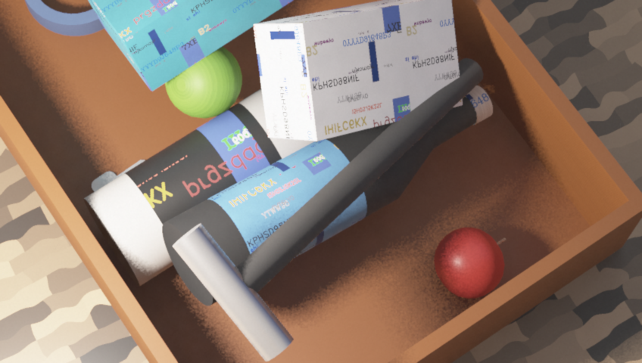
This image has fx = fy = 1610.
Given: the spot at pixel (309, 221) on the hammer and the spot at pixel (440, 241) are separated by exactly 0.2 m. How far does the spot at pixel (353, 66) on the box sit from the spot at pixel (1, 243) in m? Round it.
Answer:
about 0.4 m
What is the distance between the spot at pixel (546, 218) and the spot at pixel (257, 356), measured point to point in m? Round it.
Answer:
about 0.3 m
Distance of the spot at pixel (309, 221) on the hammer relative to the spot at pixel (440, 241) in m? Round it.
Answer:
0.2 m
